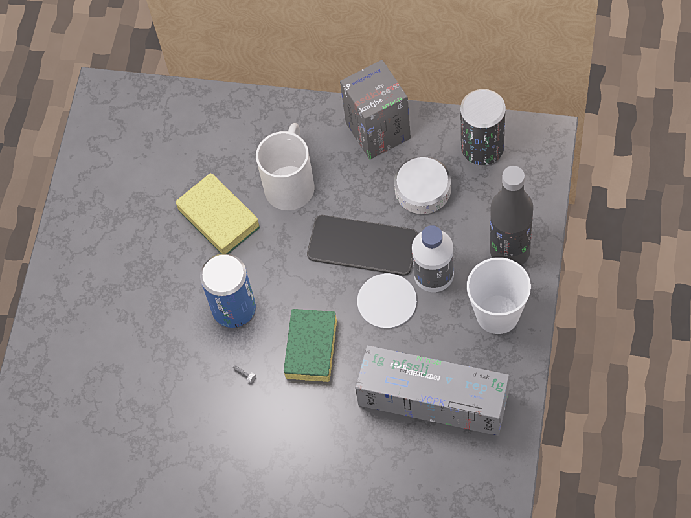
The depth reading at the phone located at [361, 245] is 2.5 meters.
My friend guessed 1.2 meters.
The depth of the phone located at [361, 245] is 2.5 meters.
